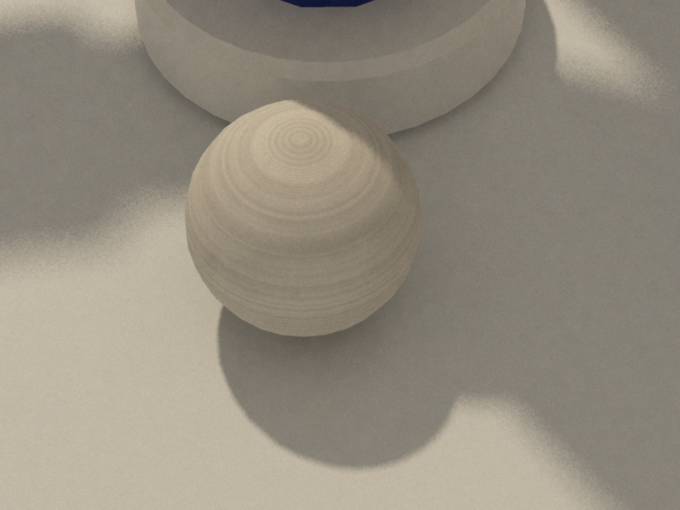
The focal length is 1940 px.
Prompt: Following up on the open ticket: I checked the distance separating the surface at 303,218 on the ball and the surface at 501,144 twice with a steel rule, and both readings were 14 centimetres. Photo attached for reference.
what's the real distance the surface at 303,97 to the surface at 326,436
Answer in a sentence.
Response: Taking depth into account, the surface at 303,97 and the surface at 326,436 are 13.4 centimetres apart.

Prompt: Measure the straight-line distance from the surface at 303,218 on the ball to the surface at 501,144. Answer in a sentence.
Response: The vector from the surface at 303,218 on the ball to the surface at 501,144 has a length of 14 centimetres.

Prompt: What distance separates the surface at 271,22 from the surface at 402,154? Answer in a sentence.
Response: The straight-line distance between the surface at 271,22 and the surface at 402,154 is 9.4 centimetres.

